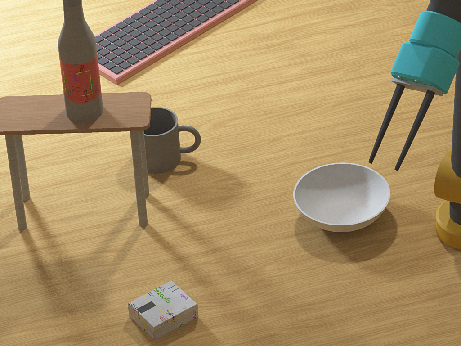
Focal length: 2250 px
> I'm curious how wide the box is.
0.09 meters
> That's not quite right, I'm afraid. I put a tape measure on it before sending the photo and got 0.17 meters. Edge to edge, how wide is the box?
0.17 meters
